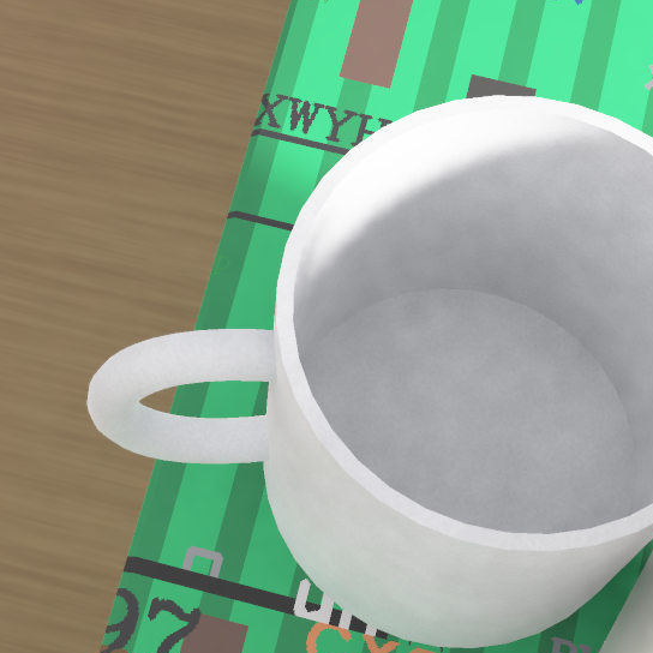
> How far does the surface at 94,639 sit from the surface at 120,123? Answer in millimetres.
Straight line: 373 mm.
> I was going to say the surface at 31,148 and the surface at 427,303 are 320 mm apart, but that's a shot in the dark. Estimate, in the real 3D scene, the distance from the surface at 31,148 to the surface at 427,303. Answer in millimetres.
Close to 800 mm.
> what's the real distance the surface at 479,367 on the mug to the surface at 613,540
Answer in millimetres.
Looks like 105 mm.
